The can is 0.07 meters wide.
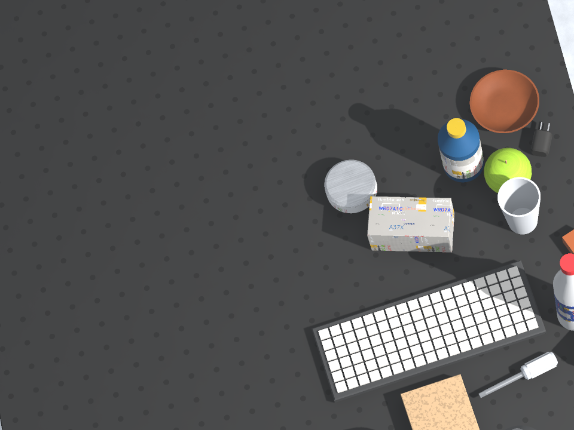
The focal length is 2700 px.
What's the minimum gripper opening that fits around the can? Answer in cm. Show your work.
Actual size = 7.0 cm (from the question)
There's nothing to calculate: the width is 7.0 cm.
